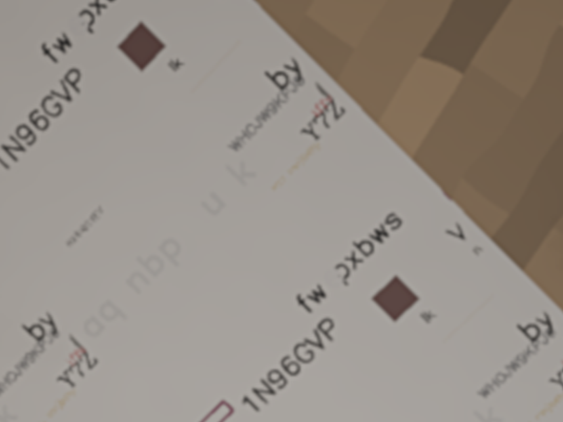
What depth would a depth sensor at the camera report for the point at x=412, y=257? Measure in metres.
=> 0.288 metres
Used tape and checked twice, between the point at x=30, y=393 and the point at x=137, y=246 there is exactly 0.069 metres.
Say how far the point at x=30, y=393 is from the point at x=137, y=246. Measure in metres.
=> 0.069 metres
